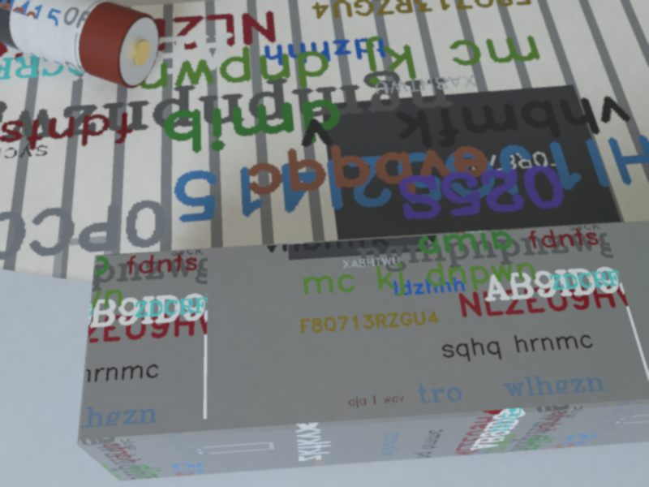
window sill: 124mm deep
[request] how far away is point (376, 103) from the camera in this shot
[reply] The camera is 256mm from point (376, 103).
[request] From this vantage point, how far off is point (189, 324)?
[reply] The camera is 171mm from point (189, 324).
